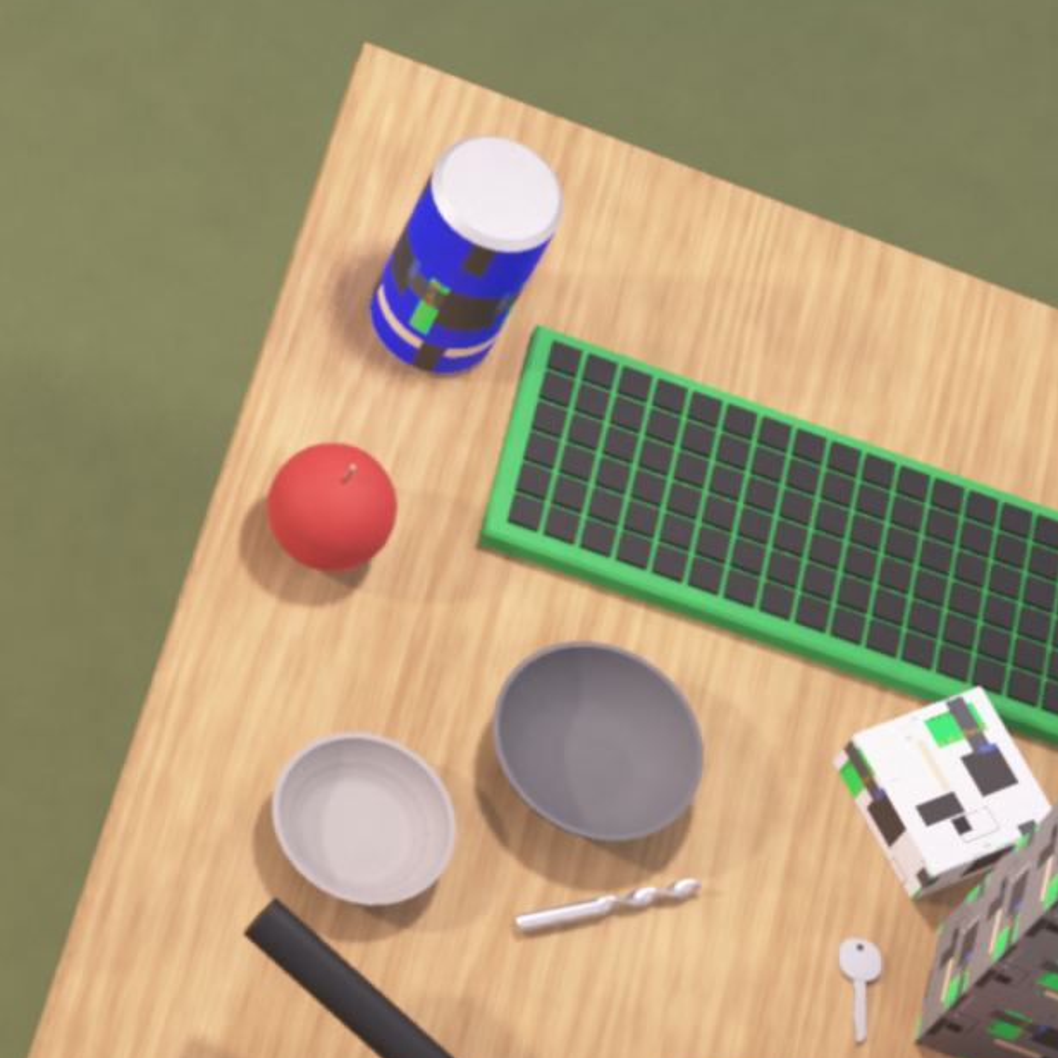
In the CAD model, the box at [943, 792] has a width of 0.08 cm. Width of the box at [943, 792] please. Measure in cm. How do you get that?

0.08 cm can't be right, so I'll go by the picture.
Distance ≈ 196.5 cm
Opposite edges: (872, 831), (1015, 749)
Size in the image = √((1015 - 872)² + (831 - 749)²) = 165 px
Focal length ≈ 4030 px
True size = distance · size in the image / focal length = 196.5 · 165 / 4030 = 8.0 cm
